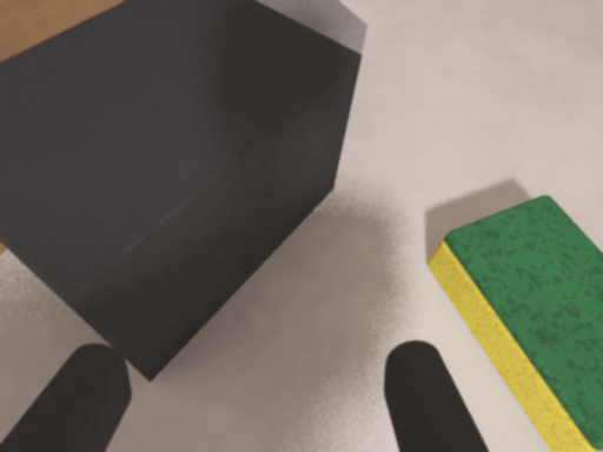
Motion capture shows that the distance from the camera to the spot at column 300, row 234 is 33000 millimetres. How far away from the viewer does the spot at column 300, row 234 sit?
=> I think there's been a mix-up: it looks like 225 millimetres, not 33000 millimetres.
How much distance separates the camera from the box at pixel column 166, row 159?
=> 132 millimetres
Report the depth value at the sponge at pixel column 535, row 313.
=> 174 millimetres
